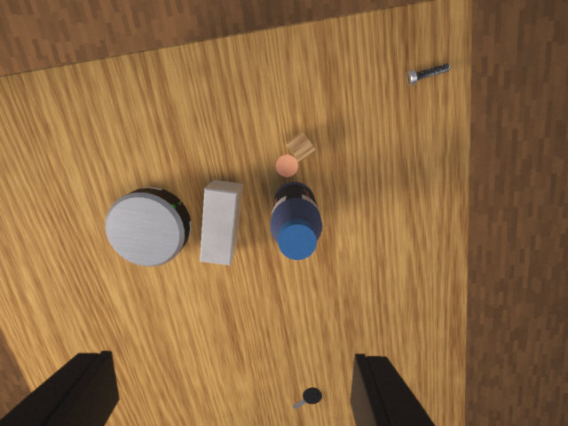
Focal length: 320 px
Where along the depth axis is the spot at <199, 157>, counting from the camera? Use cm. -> 35.1
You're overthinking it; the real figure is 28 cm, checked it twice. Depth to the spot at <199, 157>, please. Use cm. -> 28
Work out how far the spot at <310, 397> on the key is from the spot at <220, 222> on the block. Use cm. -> 23.2
